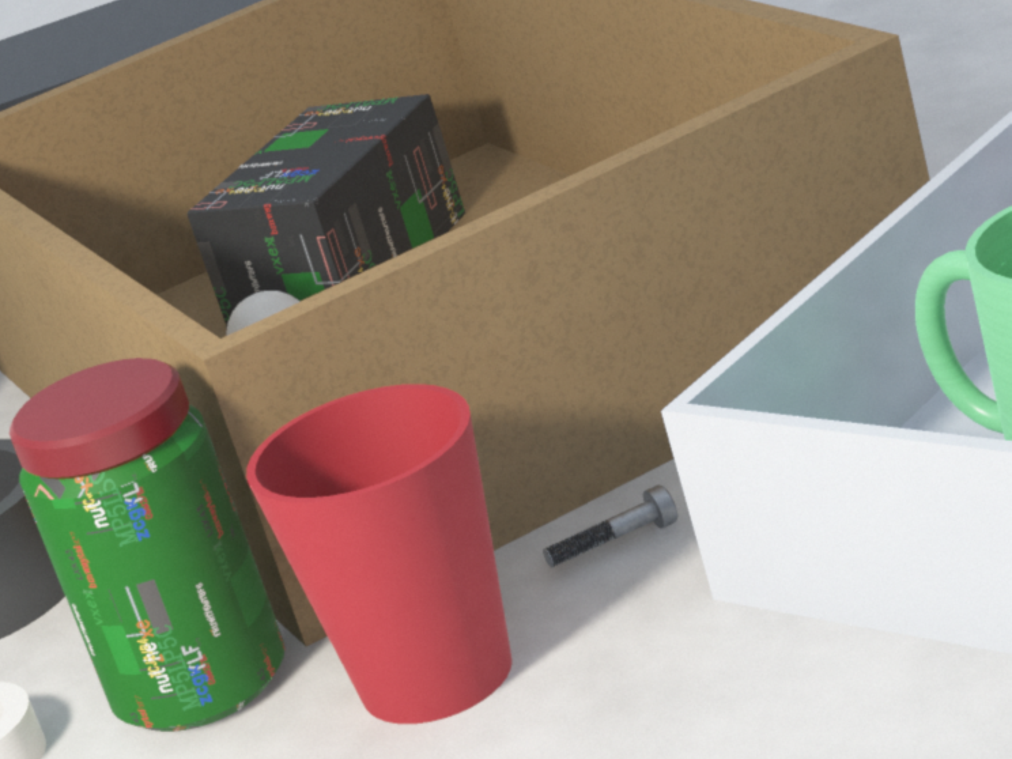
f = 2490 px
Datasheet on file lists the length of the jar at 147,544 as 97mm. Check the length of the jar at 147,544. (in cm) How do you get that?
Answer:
Real size = 9.7 cm (your figure)
There's nothing to calculate: the length is 9.7 cm.
